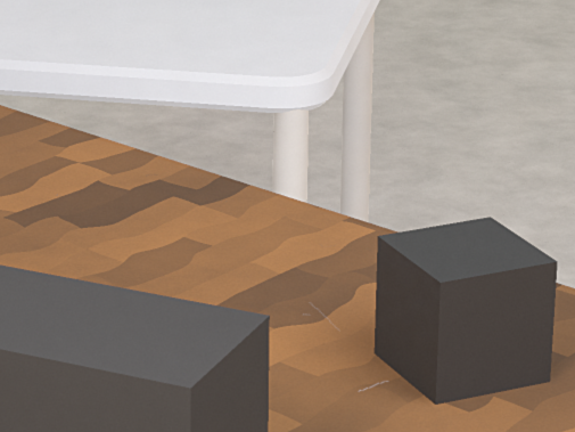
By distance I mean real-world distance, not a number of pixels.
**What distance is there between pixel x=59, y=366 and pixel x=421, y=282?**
156 mm.

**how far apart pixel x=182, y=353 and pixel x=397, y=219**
2243 mm.

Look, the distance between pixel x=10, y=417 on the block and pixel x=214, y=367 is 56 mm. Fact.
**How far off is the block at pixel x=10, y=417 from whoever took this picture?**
599 mm.

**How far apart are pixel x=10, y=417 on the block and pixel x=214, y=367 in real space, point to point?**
56 mm.

